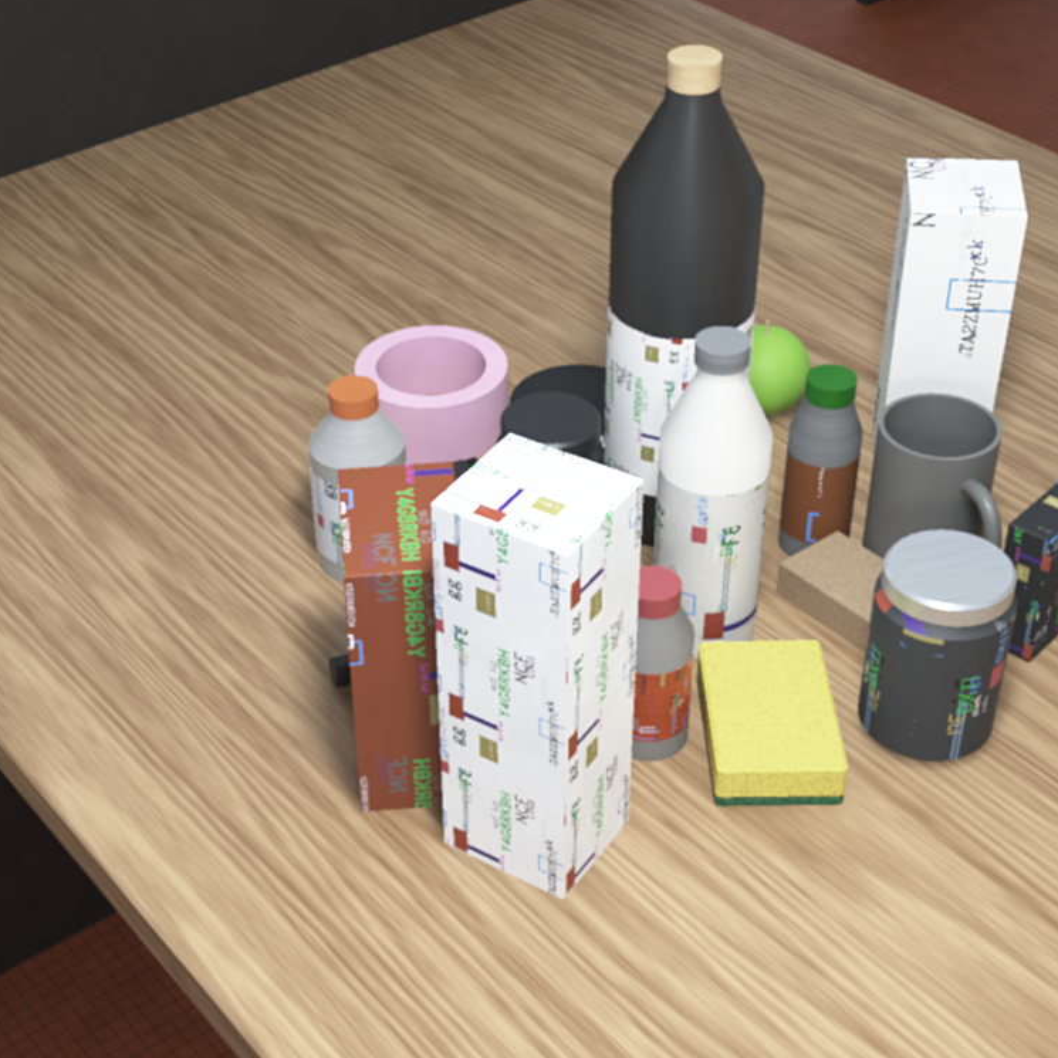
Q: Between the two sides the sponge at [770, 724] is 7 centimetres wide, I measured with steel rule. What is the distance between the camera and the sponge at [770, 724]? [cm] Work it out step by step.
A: Physical size ≈ 7.0 cm (your figure)
Edges: (703, 724), (836, 722)
Apparent size = √((836 − 703)² + (724 − 722)²) = 133 px
Focal length ≈ 1950 px
Depth = focal length × physical size / apparent size = 1950 × 7.0 / 133 = 102.6 cm
